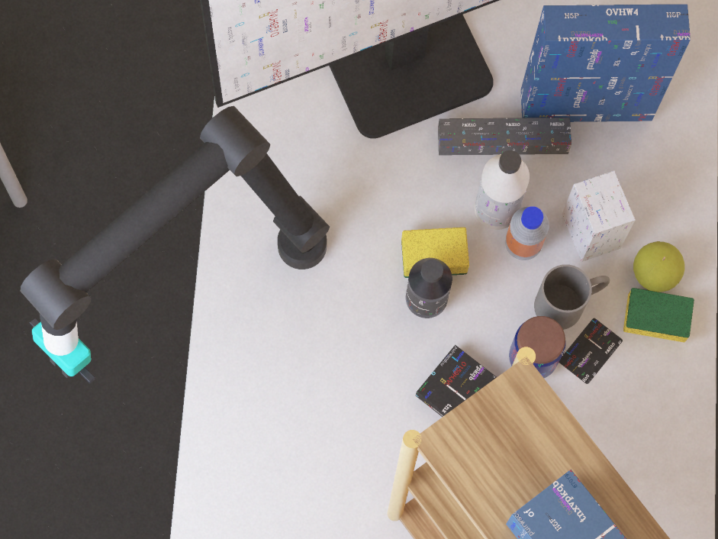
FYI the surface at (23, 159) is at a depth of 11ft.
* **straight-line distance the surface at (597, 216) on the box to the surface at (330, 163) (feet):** 1.3
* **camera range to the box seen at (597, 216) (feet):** 7.7
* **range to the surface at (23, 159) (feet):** 11
